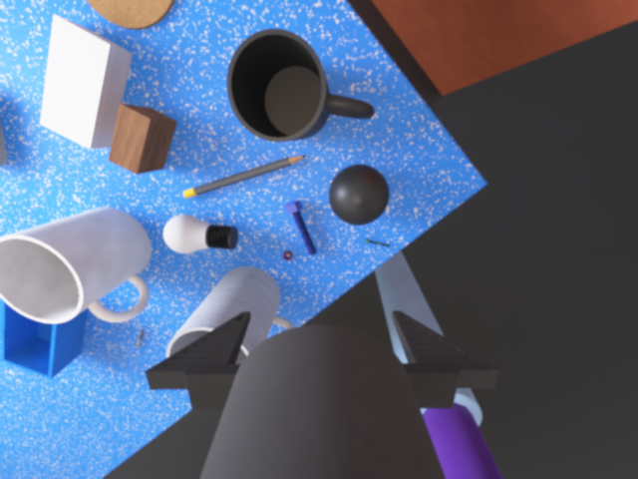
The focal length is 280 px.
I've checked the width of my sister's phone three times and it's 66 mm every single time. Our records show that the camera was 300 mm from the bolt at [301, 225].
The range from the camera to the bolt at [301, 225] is 300 mm.
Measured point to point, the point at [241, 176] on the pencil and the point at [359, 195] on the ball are 128 mm apart.
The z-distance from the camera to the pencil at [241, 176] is 290 mm.
